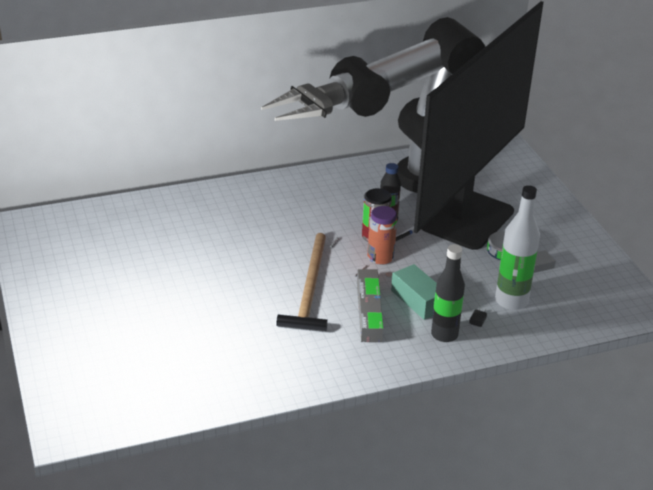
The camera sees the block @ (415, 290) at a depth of 2.6 m.
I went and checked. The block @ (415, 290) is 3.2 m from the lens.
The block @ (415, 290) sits 3.2 m from the camera.
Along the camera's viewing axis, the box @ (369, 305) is 3.2 m out.
